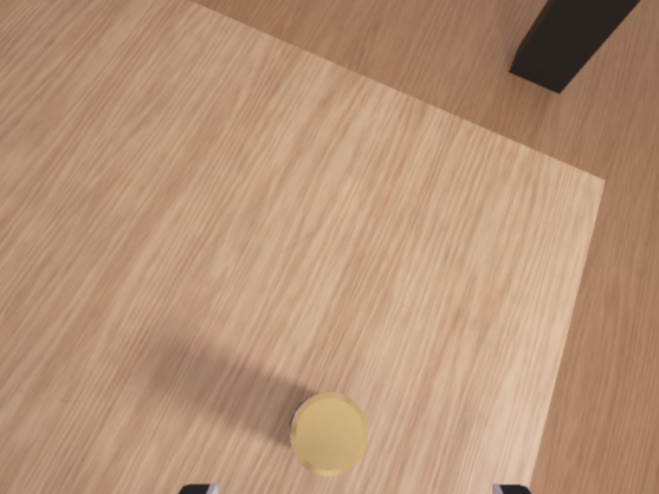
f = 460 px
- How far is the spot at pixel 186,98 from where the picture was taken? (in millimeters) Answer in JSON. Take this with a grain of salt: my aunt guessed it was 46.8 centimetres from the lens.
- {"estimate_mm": 535}
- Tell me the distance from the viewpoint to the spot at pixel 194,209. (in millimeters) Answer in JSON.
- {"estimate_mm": 492}
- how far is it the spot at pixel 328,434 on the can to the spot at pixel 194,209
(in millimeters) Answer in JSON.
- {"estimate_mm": 286}
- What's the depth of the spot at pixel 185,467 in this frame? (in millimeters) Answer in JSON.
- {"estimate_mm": 412}
